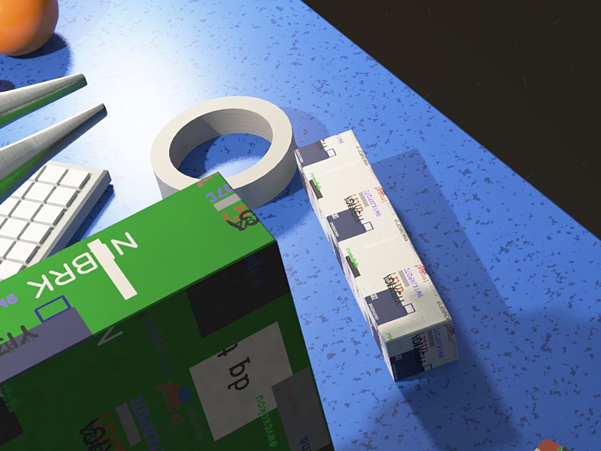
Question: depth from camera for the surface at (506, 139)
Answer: Approx. 222.4 cm.

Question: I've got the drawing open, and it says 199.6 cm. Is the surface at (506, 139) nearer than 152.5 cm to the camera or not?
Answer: No.

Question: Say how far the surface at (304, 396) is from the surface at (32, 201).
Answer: Approx. 38.6 cm.

